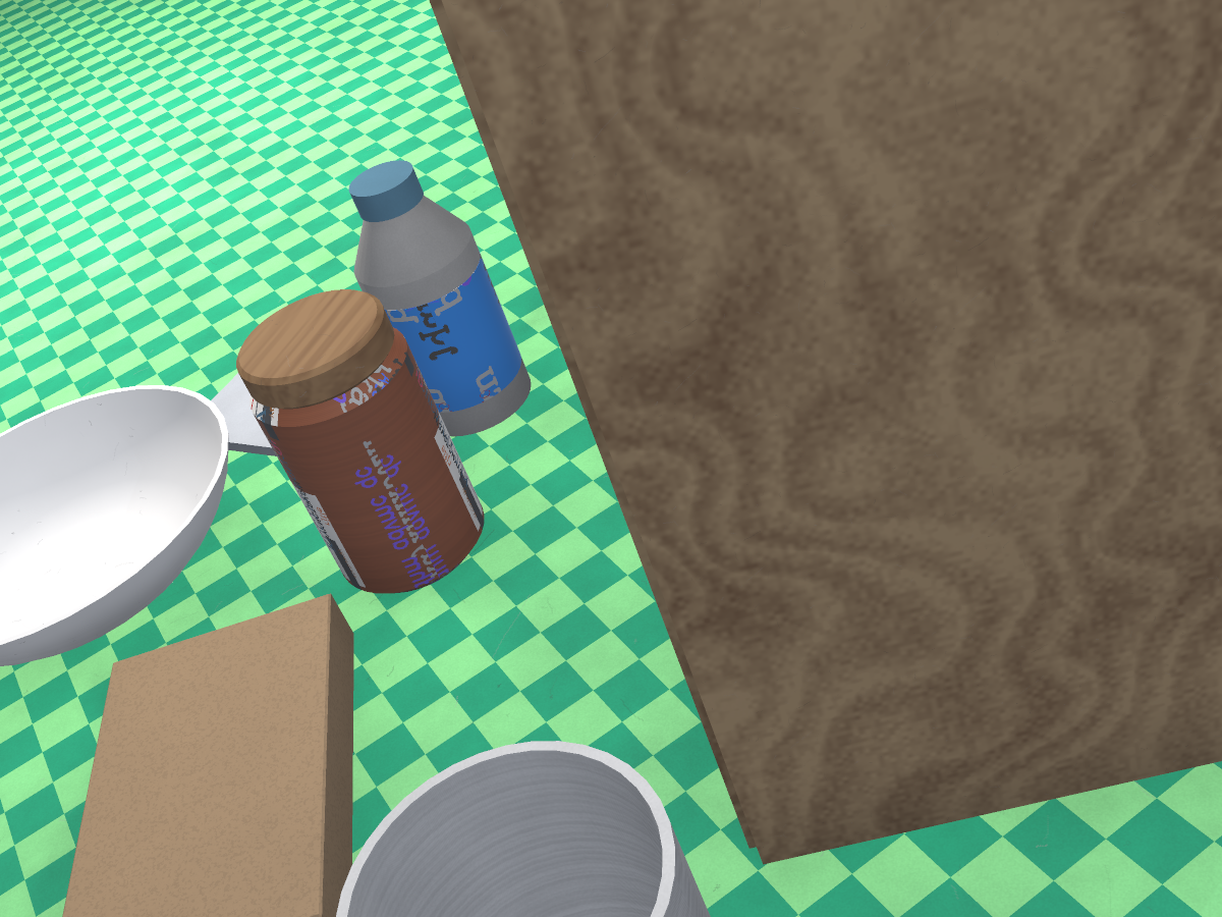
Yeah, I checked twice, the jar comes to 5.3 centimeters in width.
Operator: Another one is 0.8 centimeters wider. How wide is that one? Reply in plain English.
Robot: Going by the figure you gave, it's 6.1 centimeters.
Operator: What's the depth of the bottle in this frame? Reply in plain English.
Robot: The bottle has a depth from the camera of 52.3 centimeters.
